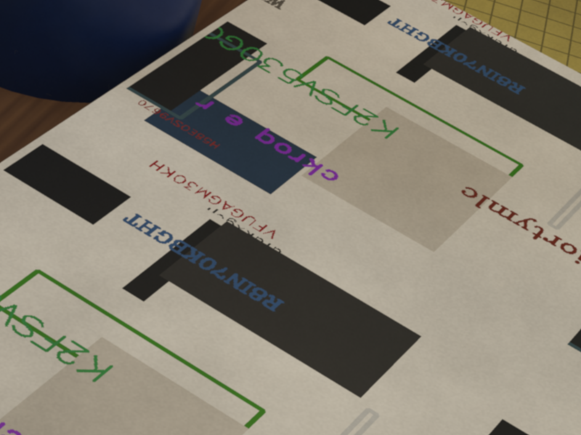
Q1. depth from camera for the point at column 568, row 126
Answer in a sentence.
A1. The camera sees the point at column 568, row 126 at a depth of 0.544 metres.

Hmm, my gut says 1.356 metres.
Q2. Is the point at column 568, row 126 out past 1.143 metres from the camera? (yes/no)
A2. no

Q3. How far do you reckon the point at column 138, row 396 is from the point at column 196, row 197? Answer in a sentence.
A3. The vector from the point at column 138, row 396 to the point at column 196, row 197 has a length of 0.071 metres.

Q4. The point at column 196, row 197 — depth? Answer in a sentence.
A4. The point at column 196, row 197 sits 0.482 metres from the camera.

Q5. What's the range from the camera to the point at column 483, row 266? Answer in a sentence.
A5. Measured from the camera, the point at column 483, row 266 is 0.487 metres away.

